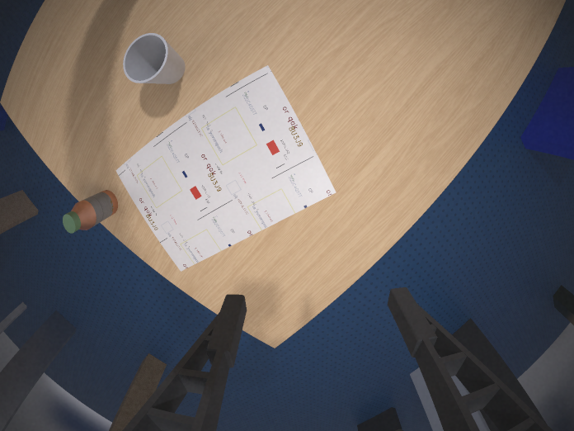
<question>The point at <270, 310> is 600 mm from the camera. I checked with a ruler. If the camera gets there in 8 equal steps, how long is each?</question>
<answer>That comes to 75 mm.</answer>
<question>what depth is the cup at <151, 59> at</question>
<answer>The camera is 372 mm from the cup at <151, 59>.</answer>
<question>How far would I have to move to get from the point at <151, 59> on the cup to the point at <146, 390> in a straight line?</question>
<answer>Straight line: 2634 mm.</answer>
